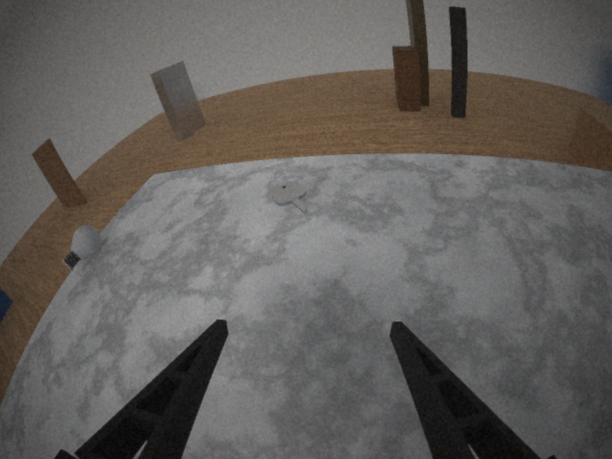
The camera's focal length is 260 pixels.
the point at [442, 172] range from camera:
8 inches.
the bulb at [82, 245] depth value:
8 inches.
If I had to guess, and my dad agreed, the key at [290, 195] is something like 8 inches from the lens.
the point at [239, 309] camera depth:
6 inches.
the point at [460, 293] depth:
5 inches.
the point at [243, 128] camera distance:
91 inches.
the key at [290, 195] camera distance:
9 inches.
